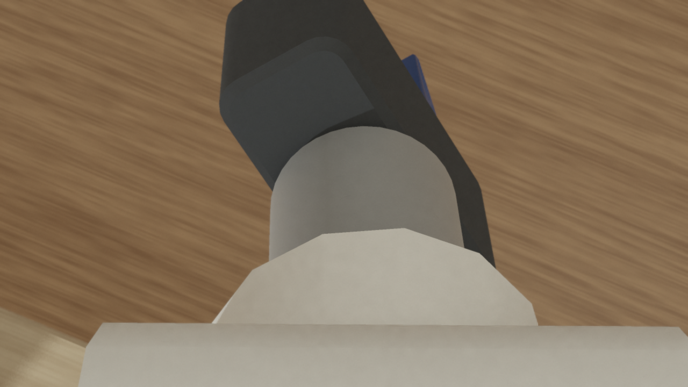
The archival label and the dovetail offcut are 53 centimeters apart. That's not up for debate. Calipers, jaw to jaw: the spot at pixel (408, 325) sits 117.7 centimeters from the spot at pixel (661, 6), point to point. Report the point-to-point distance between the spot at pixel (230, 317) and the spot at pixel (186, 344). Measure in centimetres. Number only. 5.5
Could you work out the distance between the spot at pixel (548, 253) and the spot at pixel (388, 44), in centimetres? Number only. 98.2
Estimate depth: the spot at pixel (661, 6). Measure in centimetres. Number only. 145.7
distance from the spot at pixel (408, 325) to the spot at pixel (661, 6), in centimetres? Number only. 117.7
